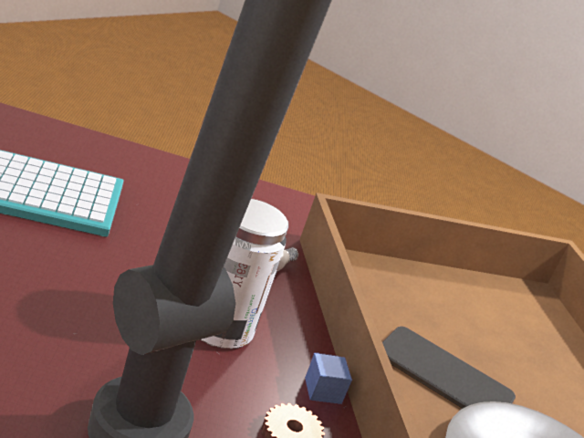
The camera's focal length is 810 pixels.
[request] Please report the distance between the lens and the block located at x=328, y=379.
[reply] The distance from the camera to the block located at x=328, y=379 is 32.3 in.
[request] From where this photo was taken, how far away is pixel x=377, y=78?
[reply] Measured from the camera, pixel x=377, y=78 is 180.3 in away.
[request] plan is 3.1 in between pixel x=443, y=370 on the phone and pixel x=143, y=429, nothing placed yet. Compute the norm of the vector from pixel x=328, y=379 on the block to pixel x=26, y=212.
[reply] The straight-line distance between pixel x=328, y=379 on the block and pixel x=26, y=212 is 16 in.
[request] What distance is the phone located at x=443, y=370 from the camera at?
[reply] Seen from the camera, the phone located at x=443, y=370 lies at a depth of 36.4 in.
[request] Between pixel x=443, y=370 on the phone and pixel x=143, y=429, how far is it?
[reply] The Euclidean distance from pixel x=443, y=370 on the phone to pixel x=143, y=429 measures 15.1 in.
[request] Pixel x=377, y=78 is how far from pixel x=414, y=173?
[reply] The vector from pixel x=414, y=173 to pixel x=377, y=78 has a length of 39.2 in.
